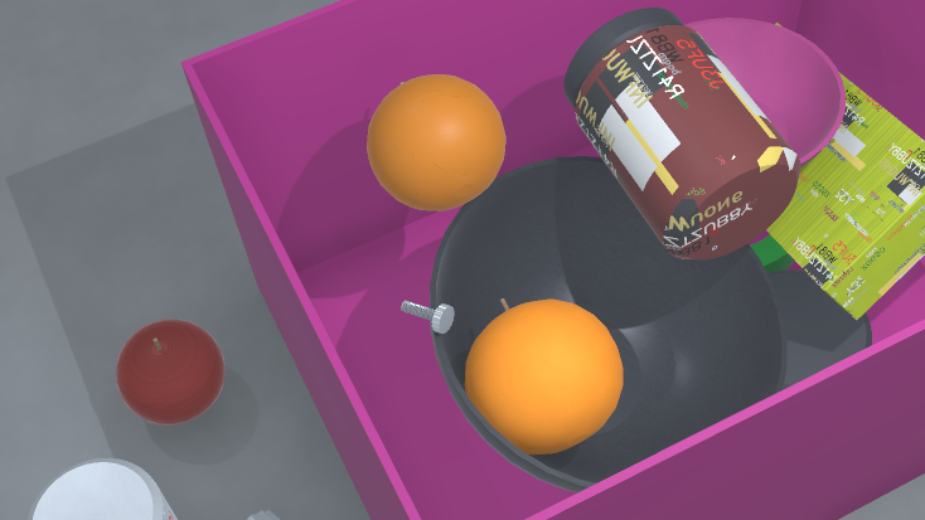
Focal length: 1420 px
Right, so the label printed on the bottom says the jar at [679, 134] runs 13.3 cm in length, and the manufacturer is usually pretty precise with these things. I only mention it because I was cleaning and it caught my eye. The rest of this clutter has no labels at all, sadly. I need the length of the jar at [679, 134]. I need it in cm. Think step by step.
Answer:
Physical size ≈ 13.3 cm, as given
Answer: 13.3 cm
